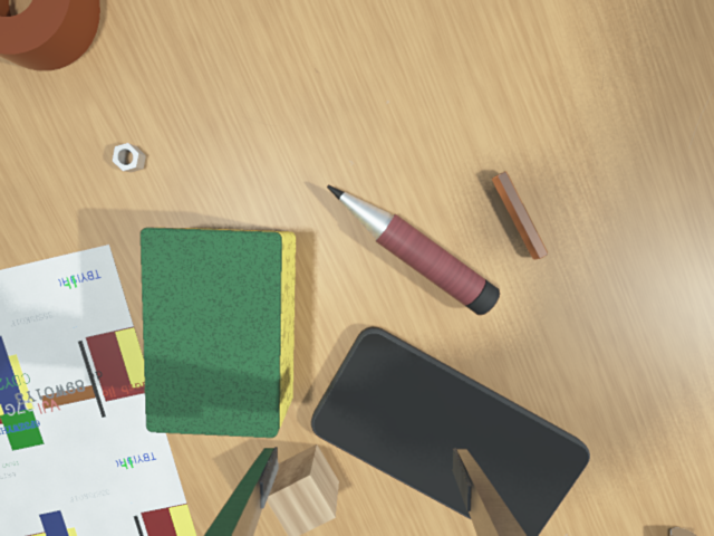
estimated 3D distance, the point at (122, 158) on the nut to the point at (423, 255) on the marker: 170mm
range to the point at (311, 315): 205mm
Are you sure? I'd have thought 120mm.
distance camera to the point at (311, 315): 205mm
